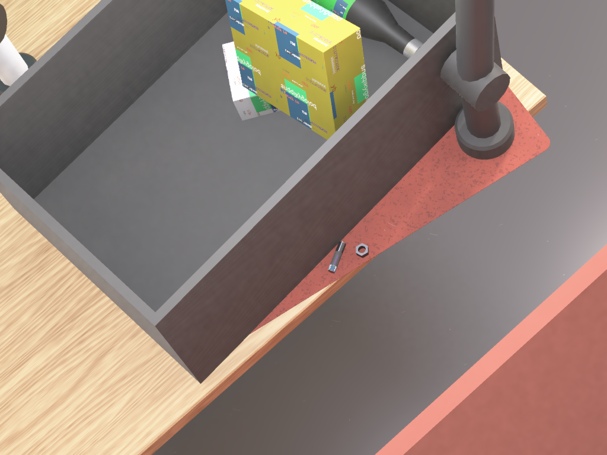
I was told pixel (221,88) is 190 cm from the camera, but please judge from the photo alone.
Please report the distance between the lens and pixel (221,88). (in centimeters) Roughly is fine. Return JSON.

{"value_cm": 222}

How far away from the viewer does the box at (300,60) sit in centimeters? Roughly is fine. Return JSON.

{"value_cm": 196}

